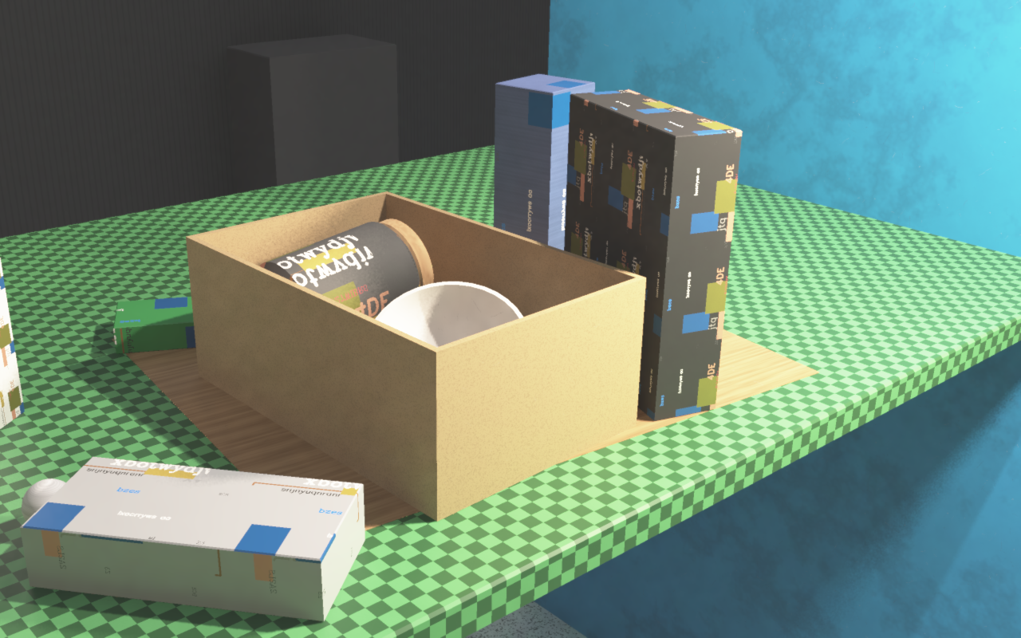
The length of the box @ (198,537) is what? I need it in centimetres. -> 19
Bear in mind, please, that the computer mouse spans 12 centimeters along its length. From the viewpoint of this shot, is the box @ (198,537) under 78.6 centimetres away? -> yes
